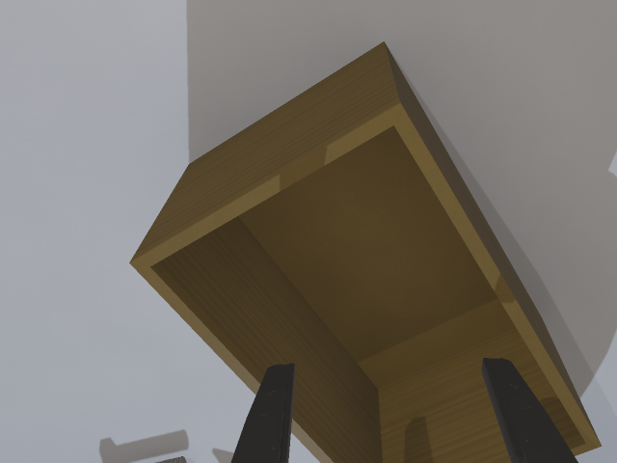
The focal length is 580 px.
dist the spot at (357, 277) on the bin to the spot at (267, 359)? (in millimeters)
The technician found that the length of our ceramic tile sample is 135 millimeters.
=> 49 millimeters
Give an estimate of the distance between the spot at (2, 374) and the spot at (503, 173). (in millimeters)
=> 198 millimeters
